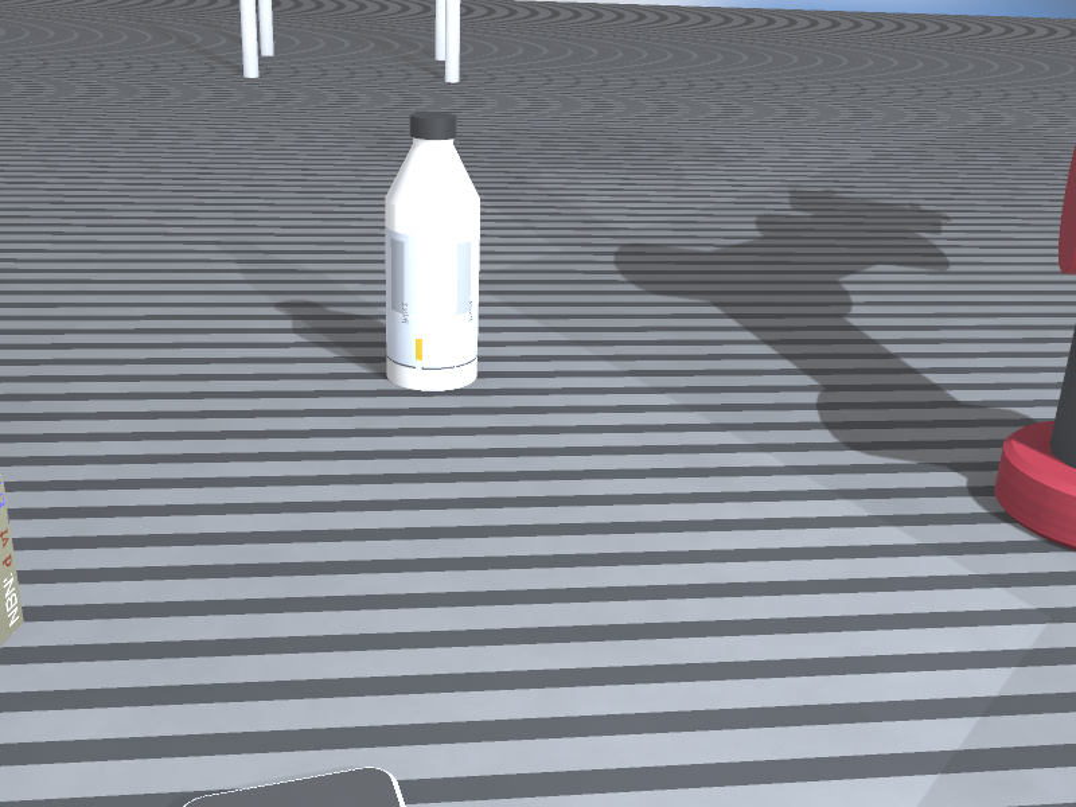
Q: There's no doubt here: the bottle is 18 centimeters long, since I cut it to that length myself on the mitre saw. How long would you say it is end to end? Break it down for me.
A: True size = 18.0 cm (your figure)
Answer: 18.0 cm
